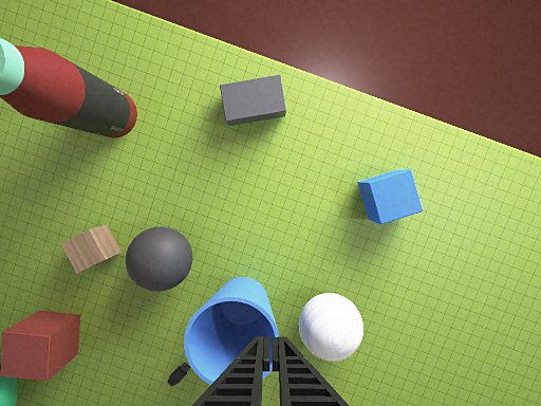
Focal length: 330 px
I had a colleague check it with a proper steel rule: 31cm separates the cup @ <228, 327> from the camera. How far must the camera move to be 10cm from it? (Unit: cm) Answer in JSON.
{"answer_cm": 21}
